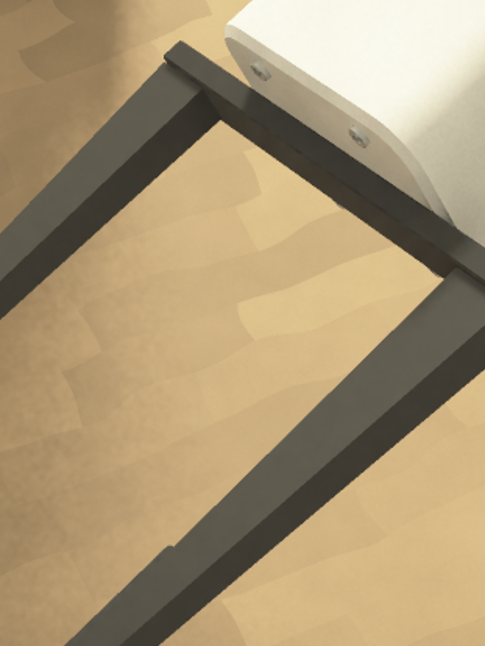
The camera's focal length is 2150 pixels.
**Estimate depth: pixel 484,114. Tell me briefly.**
About 0.416 m.

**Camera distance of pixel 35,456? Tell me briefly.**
About 0.751 m from the camera.

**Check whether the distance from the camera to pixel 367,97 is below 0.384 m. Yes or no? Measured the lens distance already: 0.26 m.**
yes

